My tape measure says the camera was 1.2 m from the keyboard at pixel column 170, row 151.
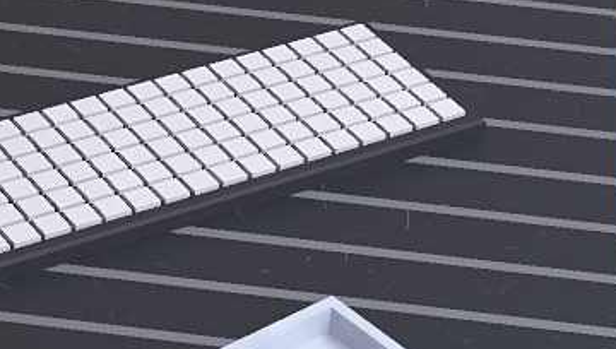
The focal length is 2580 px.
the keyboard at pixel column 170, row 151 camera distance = 1.2 m
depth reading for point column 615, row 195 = 1.22 m
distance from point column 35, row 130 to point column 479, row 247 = 0.21 m
